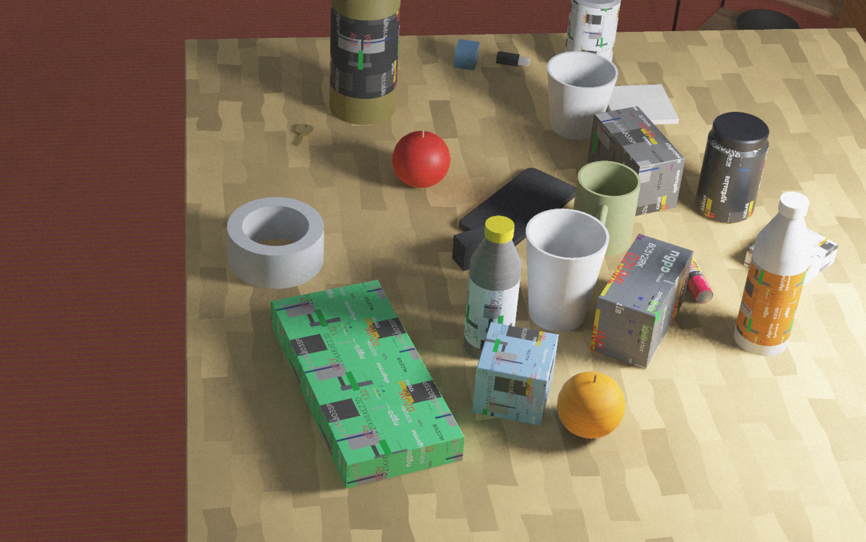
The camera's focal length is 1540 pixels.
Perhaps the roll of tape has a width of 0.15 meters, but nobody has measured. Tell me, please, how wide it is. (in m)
0.11
